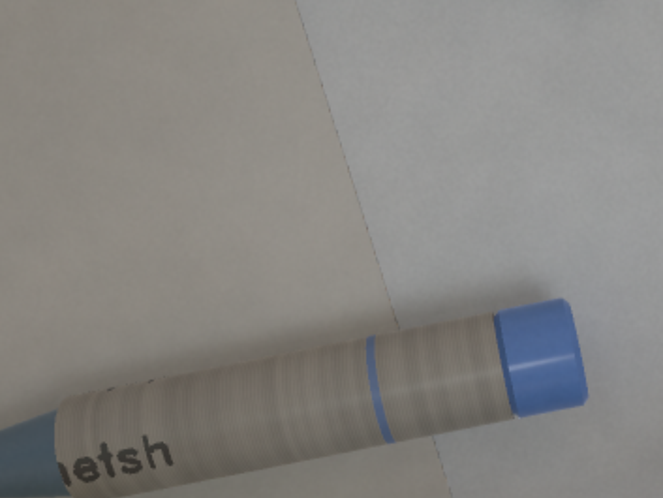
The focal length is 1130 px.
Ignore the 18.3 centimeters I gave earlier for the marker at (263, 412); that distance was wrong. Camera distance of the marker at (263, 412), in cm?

17.1 centimeters

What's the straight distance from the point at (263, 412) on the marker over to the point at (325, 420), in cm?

0.9 centimeters

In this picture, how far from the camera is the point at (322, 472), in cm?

18.8 centimeters

